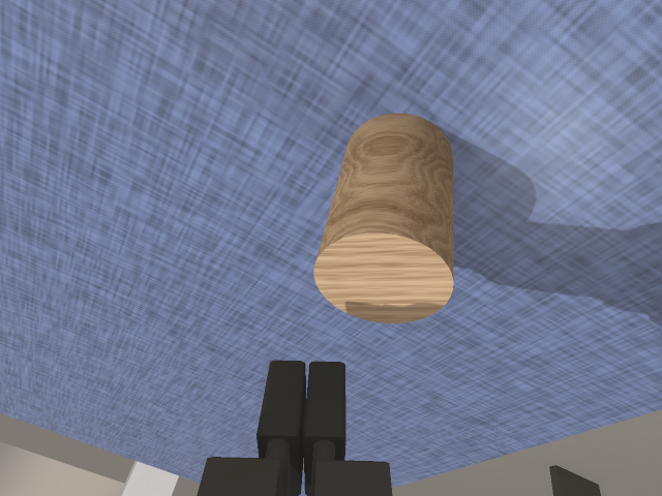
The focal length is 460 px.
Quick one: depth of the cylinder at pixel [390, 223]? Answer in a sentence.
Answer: It's 4.7 in away.
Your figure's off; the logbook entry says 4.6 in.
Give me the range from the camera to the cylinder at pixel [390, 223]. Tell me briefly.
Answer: 4.6 in.
